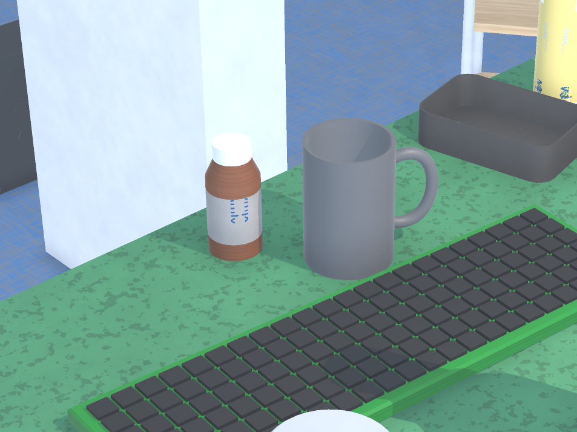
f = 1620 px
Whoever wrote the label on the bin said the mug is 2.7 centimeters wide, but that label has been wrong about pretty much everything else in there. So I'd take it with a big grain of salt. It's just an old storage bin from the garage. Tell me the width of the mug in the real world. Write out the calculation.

Distance: about 125.1 cm
Edge pixels: (302, 199), (435, 197)
Span in pixels = sqrt((435 - 302)^2 + (199 - 197)^2) = 133 px
Physical span = distance * span in pixels / focal length = 125.1 * 133 / 1620 = 10.3 cm
